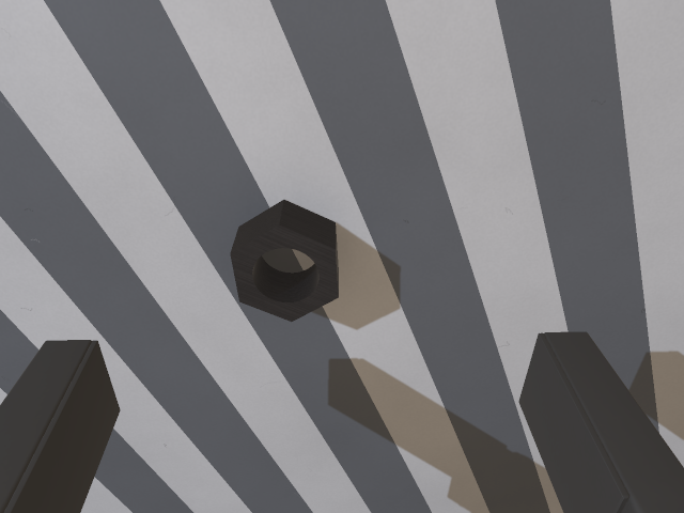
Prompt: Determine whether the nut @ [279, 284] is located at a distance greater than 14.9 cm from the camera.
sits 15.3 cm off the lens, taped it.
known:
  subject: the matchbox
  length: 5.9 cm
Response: Yes.

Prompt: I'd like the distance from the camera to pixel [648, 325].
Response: Depth: 17.1 cm.

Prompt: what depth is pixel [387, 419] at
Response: It's 19.5 cm away.

